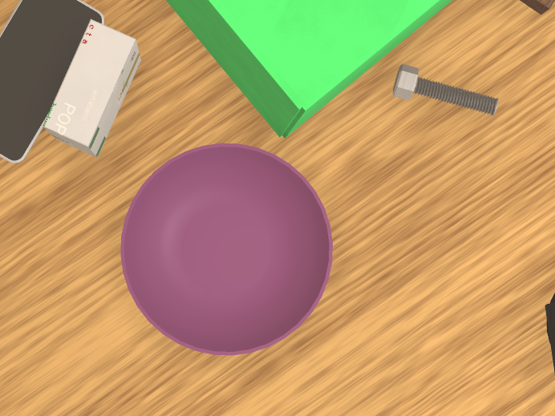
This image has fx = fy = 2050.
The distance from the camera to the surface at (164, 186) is 5.7 feet.
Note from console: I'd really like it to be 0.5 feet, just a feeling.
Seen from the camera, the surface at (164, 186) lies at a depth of 5.7 feet.
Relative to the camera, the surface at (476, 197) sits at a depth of 5.8 feet.
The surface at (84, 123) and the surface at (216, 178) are 0.6 feet apart.
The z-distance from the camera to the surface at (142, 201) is 5.6 feet.
